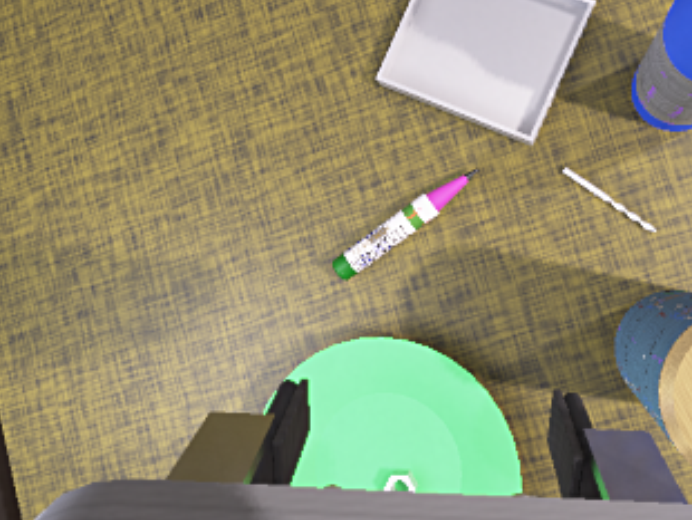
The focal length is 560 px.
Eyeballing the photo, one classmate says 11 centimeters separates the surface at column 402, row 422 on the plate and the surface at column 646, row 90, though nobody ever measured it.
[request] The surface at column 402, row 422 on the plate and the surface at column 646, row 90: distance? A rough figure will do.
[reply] 23 centimeters.
